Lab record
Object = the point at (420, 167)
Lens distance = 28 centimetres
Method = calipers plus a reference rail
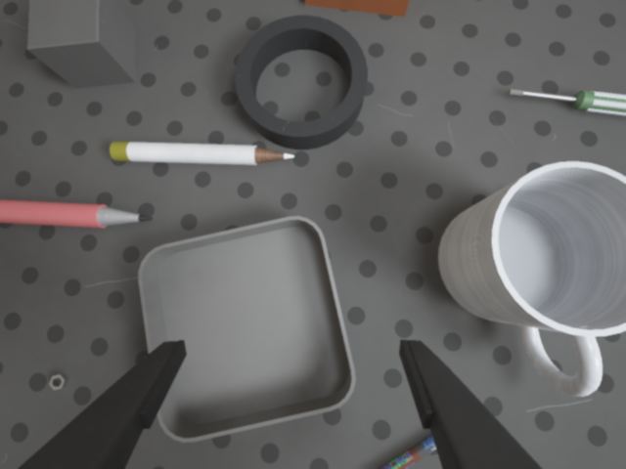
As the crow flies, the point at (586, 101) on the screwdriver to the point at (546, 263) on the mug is 12.8 centimetres.
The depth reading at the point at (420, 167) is 28 centimetres.
